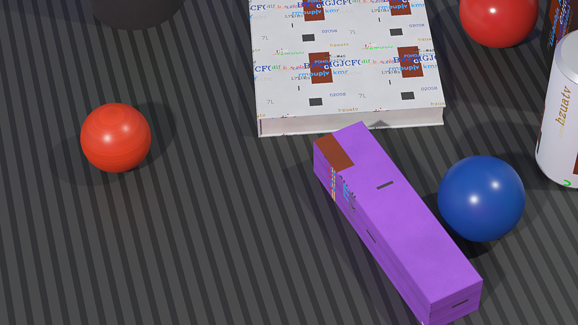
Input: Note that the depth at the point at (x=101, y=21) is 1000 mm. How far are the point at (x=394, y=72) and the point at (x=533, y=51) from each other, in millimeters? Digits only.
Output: 120
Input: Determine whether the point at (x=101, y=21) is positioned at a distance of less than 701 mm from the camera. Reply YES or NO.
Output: NO.
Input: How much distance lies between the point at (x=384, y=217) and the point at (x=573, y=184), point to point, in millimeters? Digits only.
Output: 147
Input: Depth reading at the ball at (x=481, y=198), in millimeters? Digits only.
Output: 808
